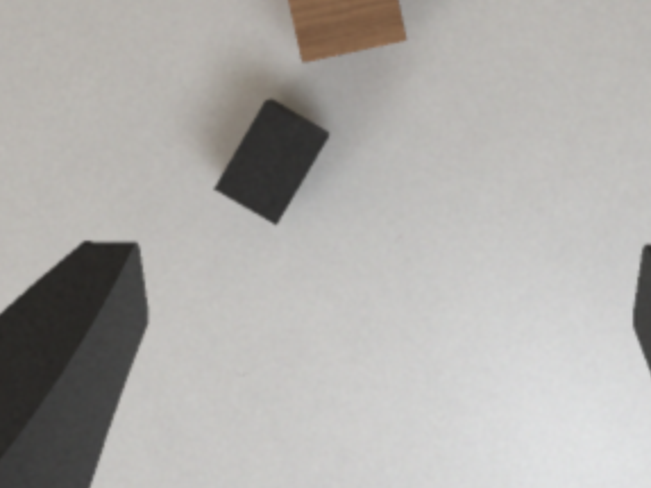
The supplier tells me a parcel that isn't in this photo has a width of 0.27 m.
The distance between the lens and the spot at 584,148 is 0.276 m.
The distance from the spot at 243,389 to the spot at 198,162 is 0.075 m.
